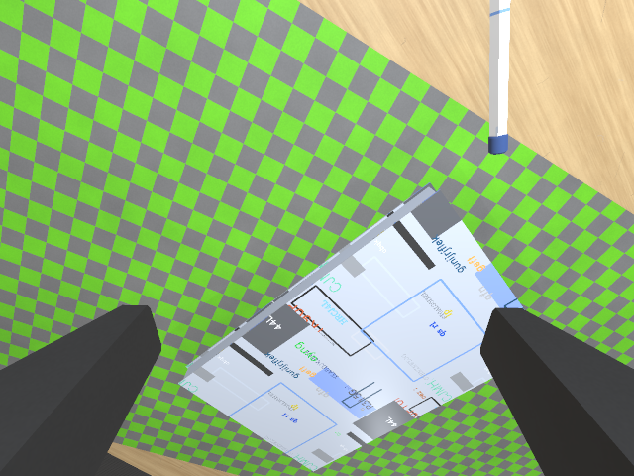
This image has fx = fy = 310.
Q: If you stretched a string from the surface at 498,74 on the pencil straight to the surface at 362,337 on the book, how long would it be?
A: The distance is about 172 millimeters.
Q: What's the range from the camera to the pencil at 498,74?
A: Depth: 152 millimeters.
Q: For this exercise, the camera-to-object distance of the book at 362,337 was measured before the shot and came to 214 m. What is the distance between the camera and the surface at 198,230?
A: Close to 195 millimeters.
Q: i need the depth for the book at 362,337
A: I think there's been a mix-up: it looks like 214 millimeters, not 214 m.
